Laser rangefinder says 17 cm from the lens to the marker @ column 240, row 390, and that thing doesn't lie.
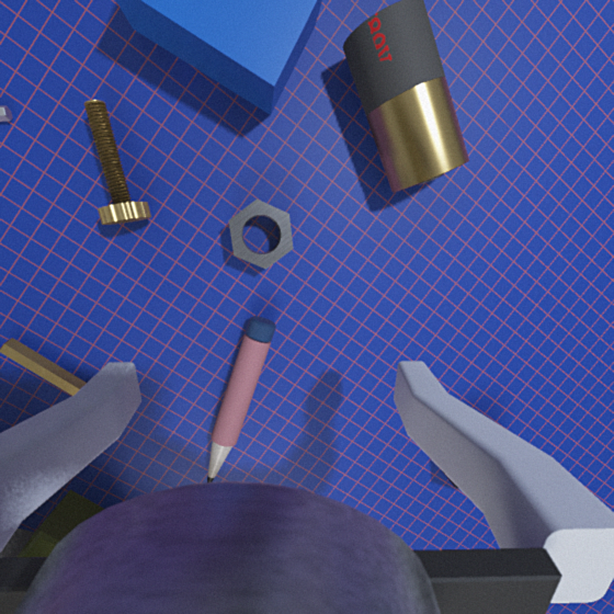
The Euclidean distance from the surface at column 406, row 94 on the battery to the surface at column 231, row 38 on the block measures 6 cm.
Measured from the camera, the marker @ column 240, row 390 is 17 cm away.
